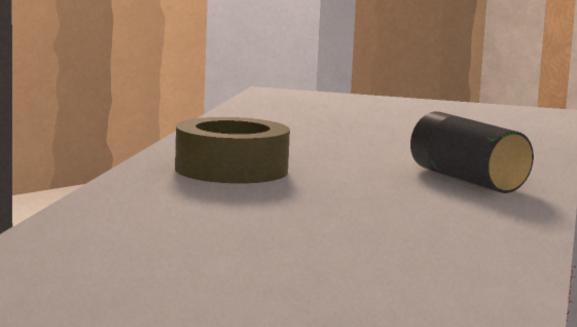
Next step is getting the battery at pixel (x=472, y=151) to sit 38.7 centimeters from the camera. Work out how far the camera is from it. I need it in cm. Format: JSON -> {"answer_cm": 50.2}
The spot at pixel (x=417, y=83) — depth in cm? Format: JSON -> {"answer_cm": 454.2}
